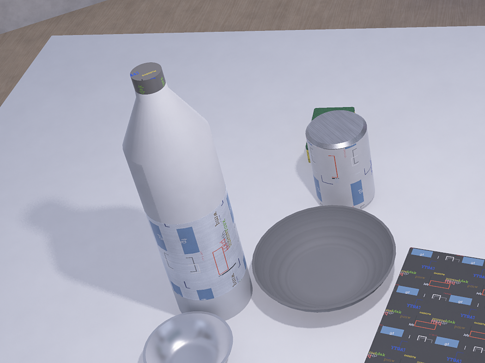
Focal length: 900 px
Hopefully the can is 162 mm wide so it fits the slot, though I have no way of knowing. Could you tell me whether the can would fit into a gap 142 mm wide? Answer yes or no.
Yes

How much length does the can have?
116 mm

